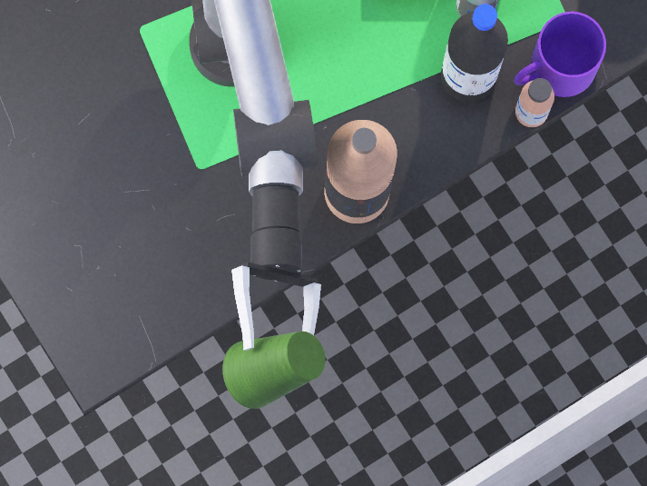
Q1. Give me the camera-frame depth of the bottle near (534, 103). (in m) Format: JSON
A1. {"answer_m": 3.68}

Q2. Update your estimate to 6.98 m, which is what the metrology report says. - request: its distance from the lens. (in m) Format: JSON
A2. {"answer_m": 6.98}

